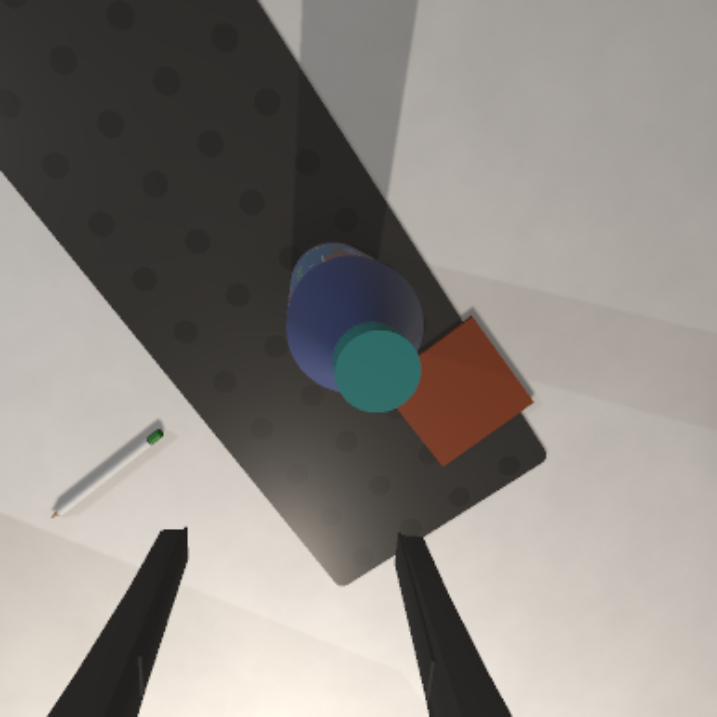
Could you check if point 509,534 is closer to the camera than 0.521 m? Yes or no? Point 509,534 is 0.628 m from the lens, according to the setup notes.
No
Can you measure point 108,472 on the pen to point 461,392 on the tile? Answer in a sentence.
The direct distance between point 108,472 on the pen and point 461,392 on the tile works out to 0.418 m.
